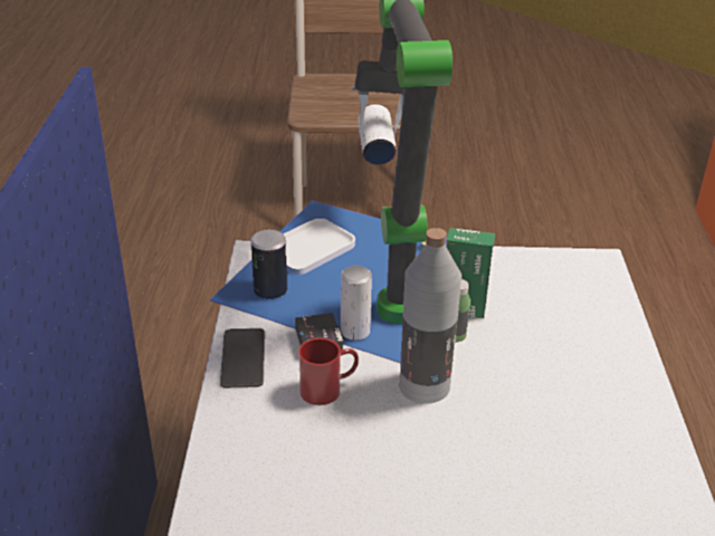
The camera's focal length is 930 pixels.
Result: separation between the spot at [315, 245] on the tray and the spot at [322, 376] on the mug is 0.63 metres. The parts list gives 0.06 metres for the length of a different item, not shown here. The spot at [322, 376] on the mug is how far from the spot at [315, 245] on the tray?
0.63 metres
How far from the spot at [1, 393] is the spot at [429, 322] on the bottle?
0.86 metres
